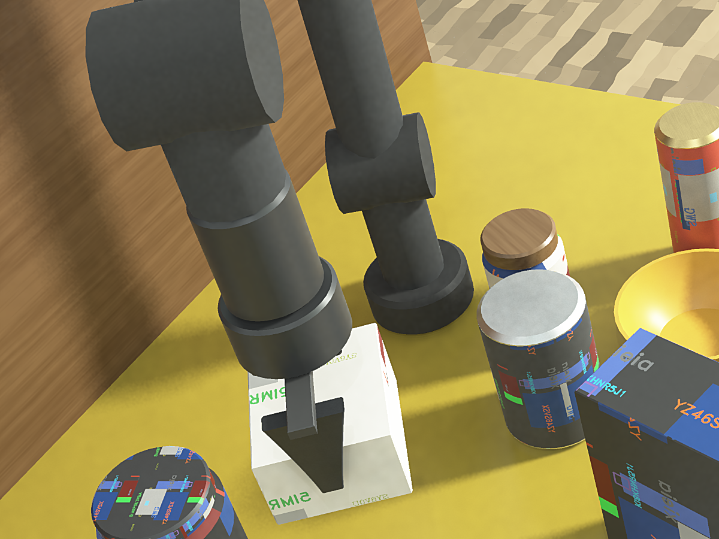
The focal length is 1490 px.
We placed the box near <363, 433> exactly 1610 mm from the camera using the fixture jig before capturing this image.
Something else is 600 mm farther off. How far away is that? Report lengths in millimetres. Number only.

2210

